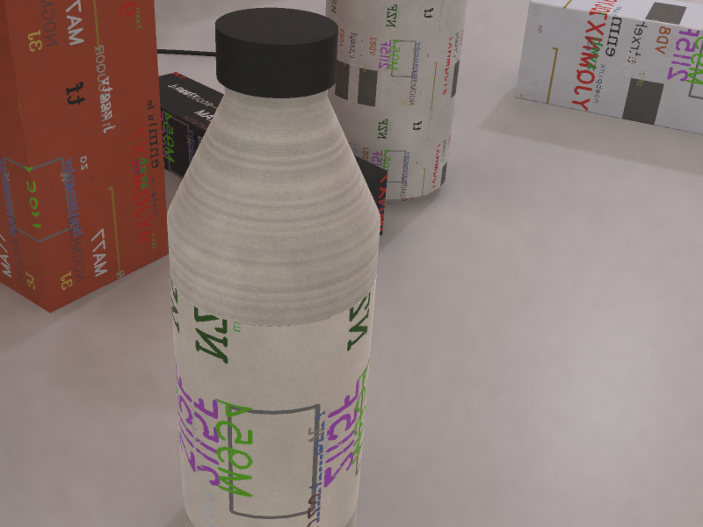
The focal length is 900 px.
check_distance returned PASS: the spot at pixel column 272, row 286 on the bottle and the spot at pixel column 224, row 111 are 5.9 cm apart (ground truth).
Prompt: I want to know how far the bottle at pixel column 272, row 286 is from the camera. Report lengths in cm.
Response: ~29.2 centimetres

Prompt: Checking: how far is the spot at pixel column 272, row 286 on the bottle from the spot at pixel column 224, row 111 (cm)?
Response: 5.9 centimetres

